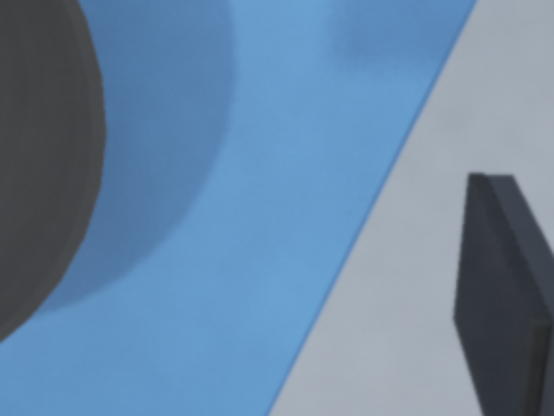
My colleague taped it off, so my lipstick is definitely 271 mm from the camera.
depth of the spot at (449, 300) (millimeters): 1174
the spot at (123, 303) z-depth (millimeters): 298
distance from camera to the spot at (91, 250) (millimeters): 291
